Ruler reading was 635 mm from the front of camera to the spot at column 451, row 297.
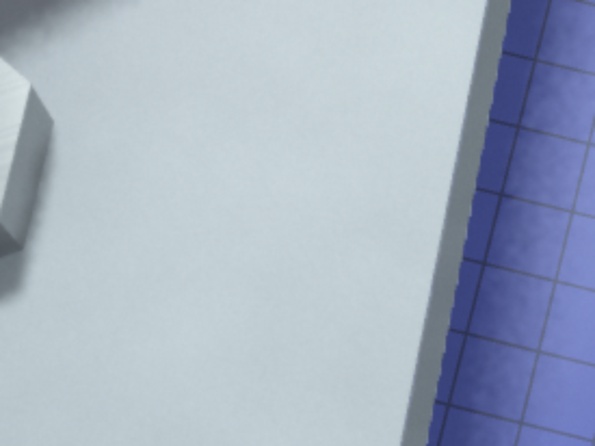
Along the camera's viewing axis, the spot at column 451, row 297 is 635 mm out.
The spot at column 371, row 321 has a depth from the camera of 389 mm.
